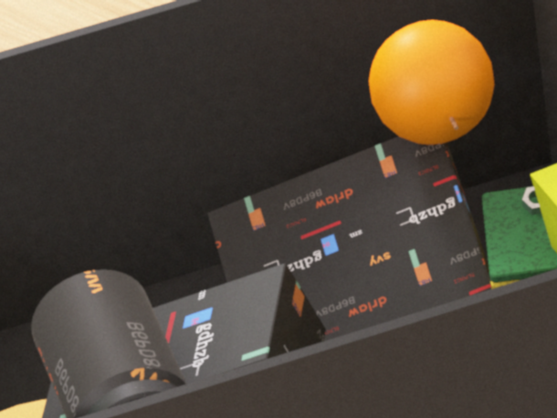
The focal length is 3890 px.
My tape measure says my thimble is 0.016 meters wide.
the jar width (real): 0.07 meters
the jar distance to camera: 2.34 meters
